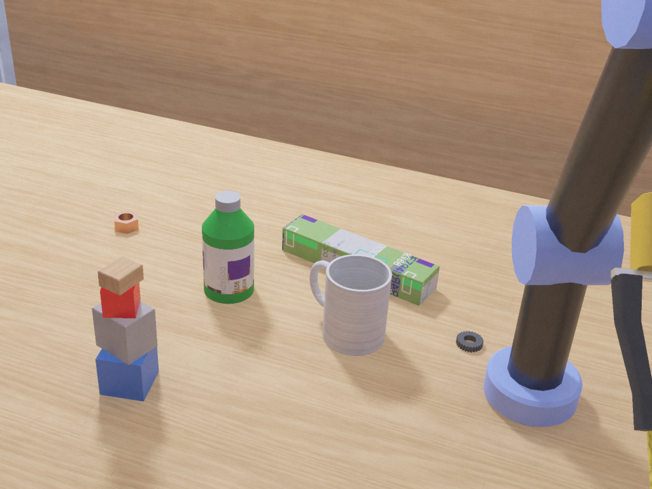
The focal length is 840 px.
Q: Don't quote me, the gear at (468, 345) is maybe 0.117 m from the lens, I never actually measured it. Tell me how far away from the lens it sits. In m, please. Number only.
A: 0.989
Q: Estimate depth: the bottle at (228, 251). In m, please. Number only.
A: 1.005
